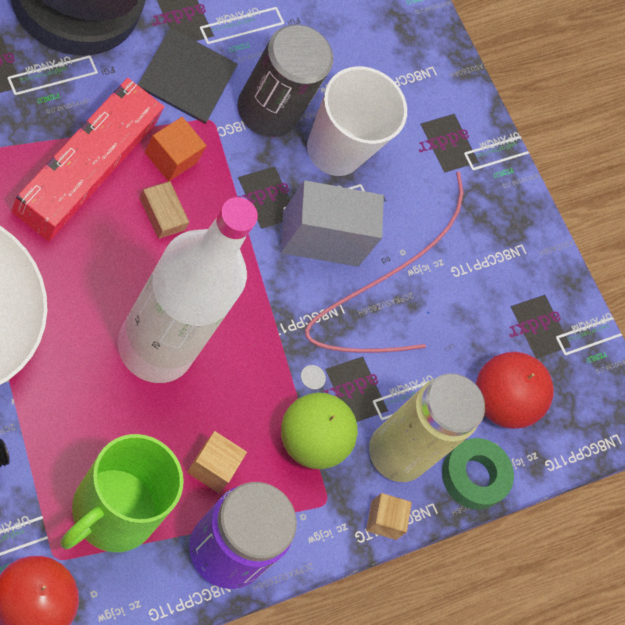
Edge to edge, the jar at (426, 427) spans 0.06 metres.
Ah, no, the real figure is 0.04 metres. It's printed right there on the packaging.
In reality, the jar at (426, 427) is 0.04 metres wide.
